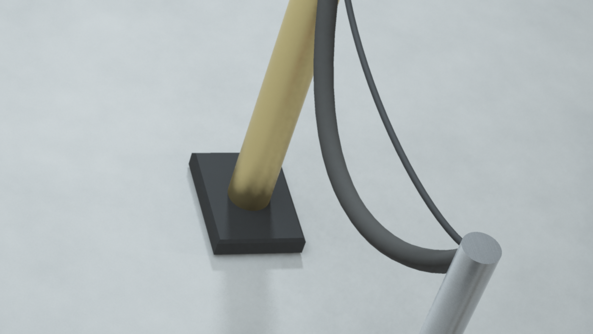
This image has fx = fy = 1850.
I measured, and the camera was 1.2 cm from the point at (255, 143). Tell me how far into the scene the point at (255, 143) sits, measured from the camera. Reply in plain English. 1.2 cm can't be right. It looks like about 1.2 m.
